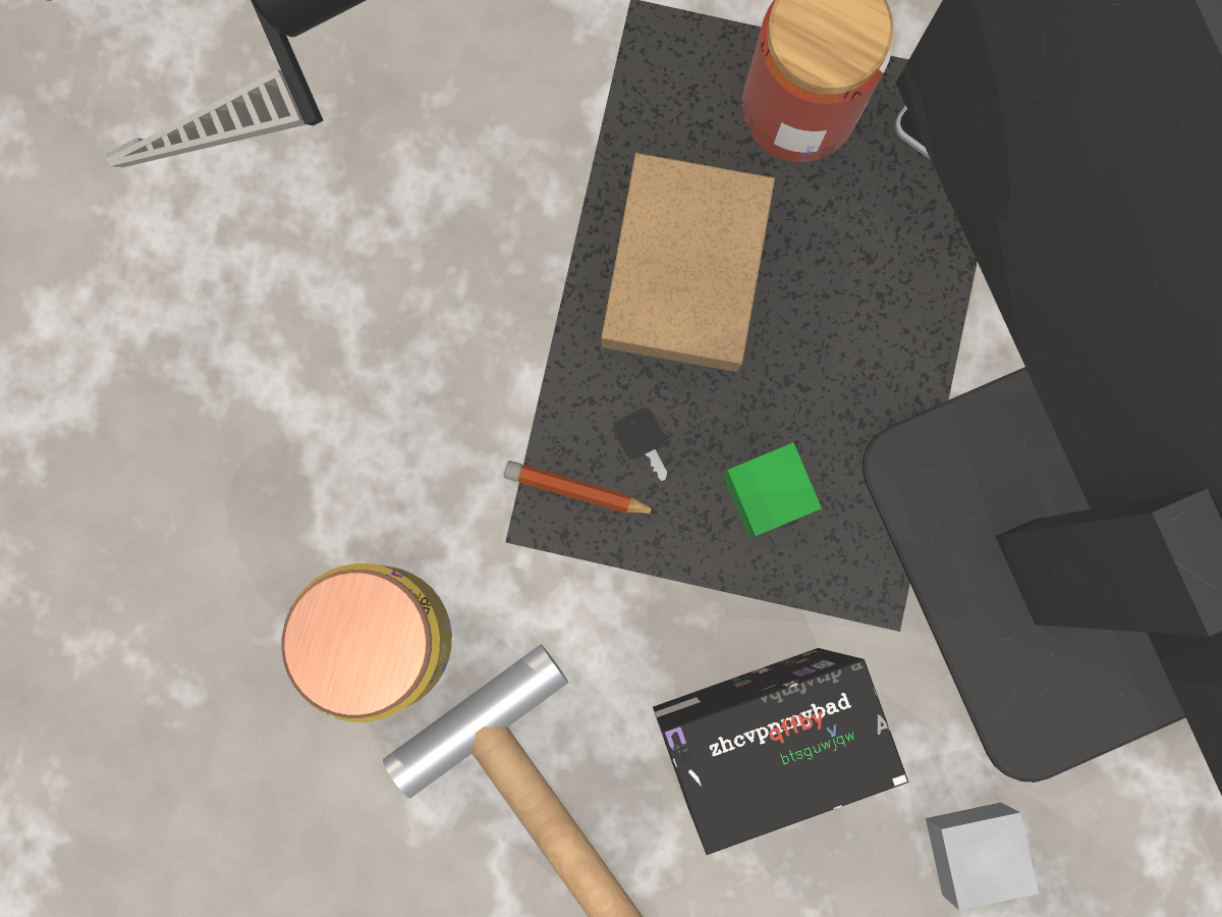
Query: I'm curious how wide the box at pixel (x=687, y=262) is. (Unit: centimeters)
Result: about 8 cm
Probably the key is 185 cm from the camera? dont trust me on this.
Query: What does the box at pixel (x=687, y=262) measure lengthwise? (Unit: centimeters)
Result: about 11.3 cm
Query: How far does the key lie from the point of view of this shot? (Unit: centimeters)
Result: about 95 cm
